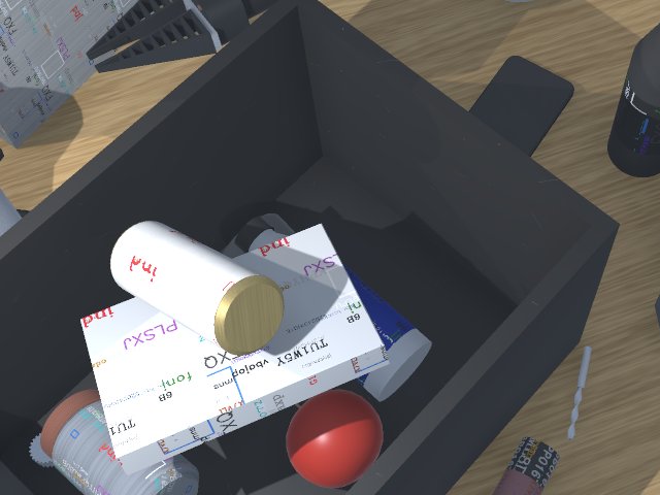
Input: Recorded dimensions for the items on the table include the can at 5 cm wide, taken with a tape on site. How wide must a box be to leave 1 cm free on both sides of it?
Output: 7 cm
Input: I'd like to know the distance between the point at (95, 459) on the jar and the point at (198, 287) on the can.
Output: 18.2 cm
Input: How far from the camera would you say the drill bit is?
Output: 89.7 cm
